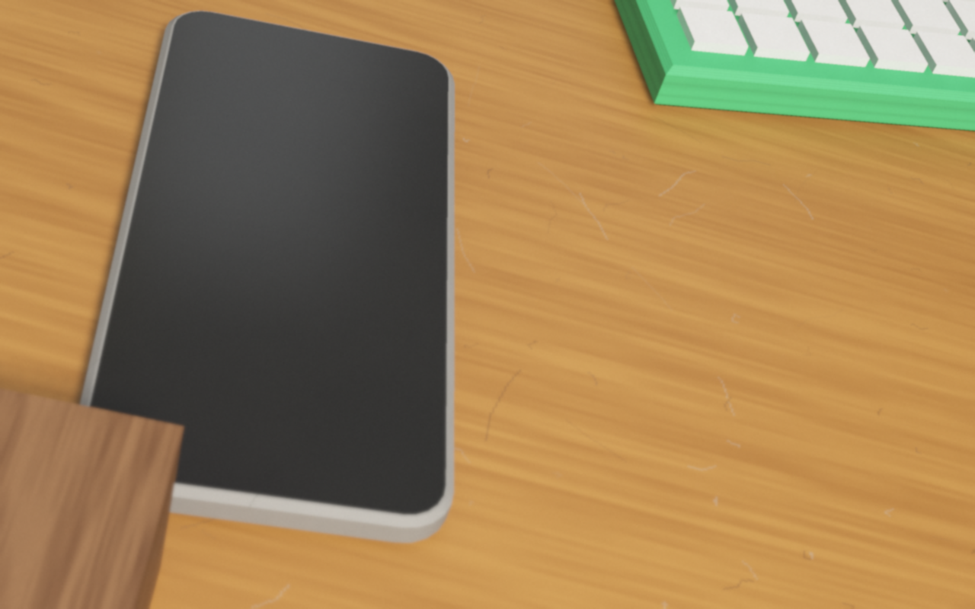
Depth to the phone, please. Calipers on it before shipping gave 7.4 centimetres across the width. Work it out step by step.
Real size = 7.4 cm, as given
Endpoints: (116, 247), (453, 312)
Size in pixels = sqrt((453 - 116)**2 + (312 - 247)**2) = 343 px
Focal length ~ 1540 px
Depth = focal length * real size / size in pixels = 1540 * 7.4 / 343 = 33.2 cm
